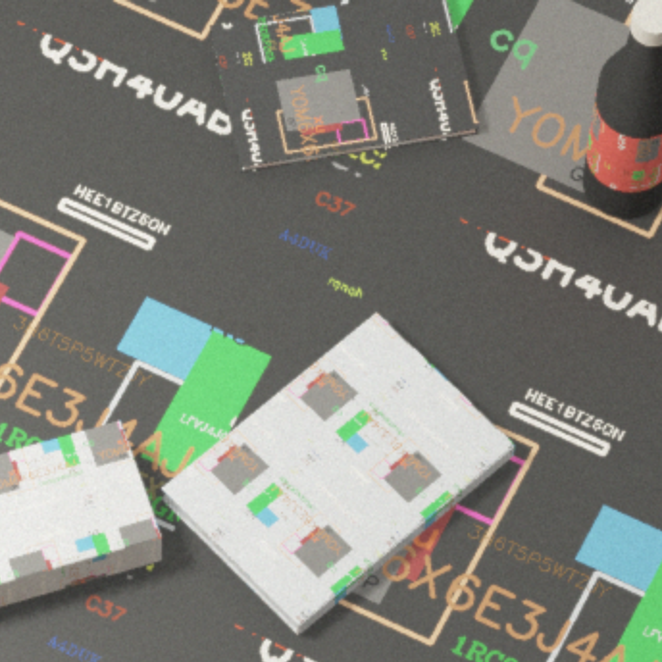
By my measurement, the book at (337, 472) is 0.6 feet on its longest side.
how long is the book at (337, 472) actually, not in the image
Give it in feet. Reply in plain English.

The span of the book at (337, 472) along its longest direction is 0.6 feet.

